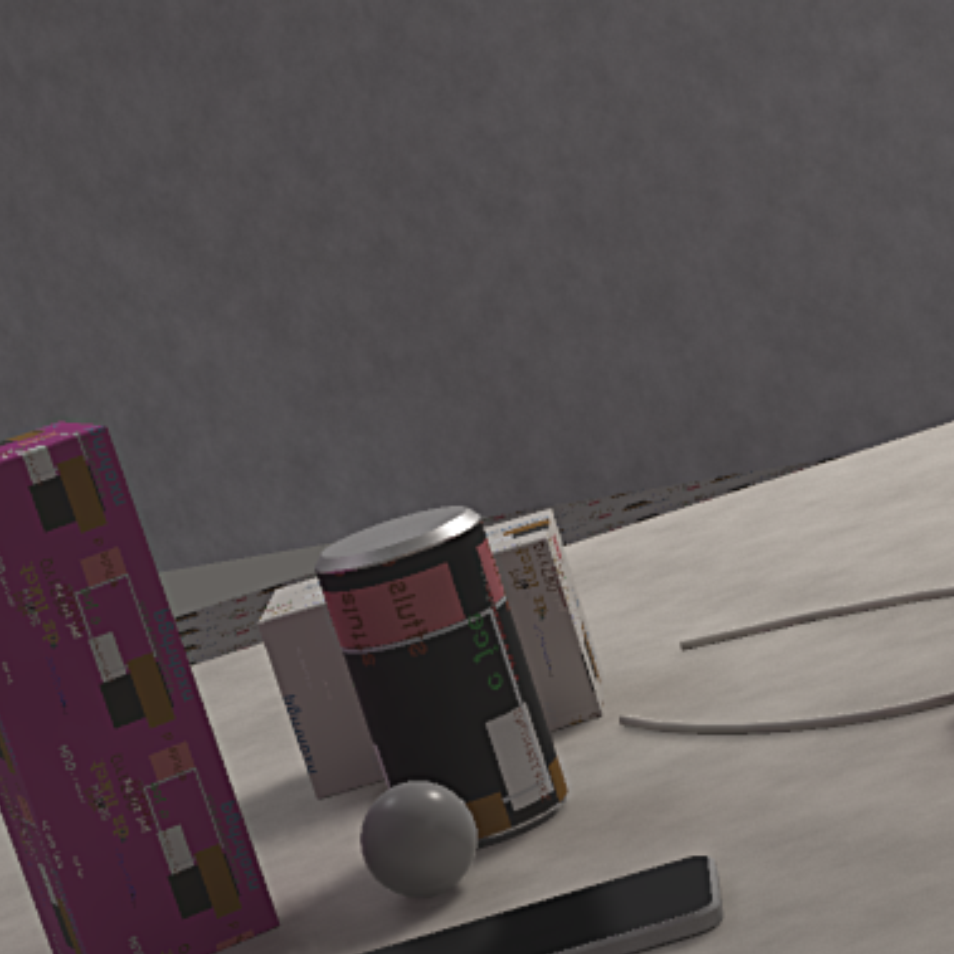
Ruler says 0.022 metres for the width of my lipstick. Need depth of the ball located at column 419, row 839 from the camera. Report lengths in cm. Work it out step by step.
Physical size ≈ 4.2 cm
Opposite edges: (361, 840), (477, 840)
Size in the image = 477 − 361 = 116 px
Focal length ≈ 3360 px
Depth = focal length × physical size / size in the image = 3360 × 4.2 / 116 = 121.7 cm
